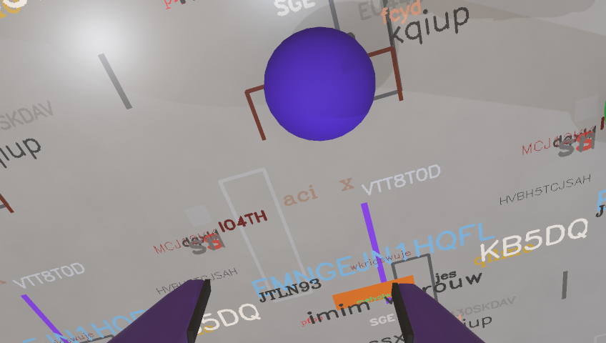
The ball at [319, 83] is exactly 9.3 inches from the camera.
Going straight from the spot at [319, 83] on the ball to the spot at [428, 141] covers 5.5 inches.
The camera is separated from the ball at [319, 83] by 9.3 inches.
